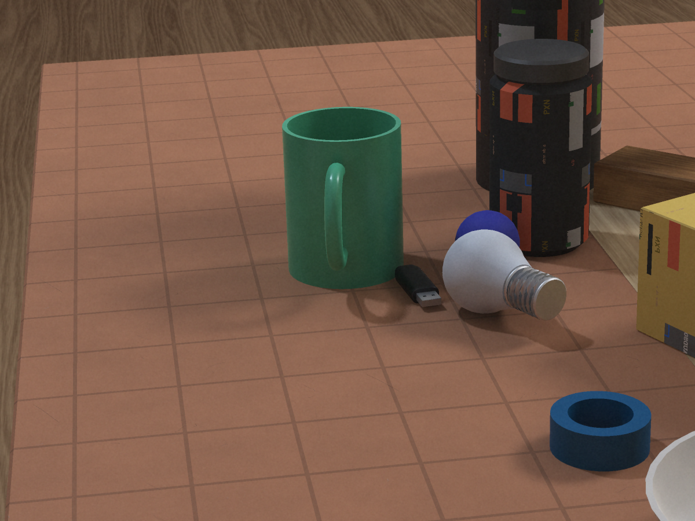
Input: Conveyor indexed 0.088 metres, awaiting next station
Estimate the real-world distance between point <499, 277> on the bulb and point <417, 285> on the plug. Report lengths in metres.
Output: approx. 0.068 metres
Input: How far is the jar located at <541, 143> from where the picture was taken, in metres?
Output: approx. 1.04 metres
